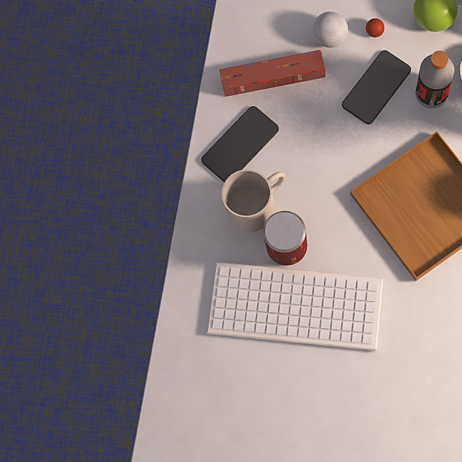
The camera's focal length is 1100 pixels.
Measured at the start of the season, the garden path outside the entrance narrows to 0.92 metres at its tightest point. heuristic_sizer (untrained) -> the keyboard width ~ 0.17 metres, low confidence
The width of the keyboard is 0.13 metres.
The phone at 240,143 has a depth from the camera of 2.03 metres.
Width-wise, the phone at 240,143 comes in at 0.07 metres.
